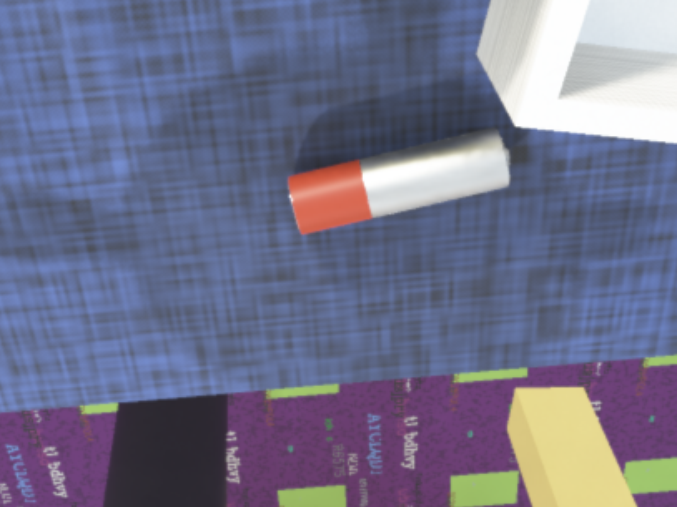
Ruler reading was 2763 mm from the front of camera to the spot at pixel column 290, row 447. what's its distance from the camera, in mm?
The depth is 2763 mm.
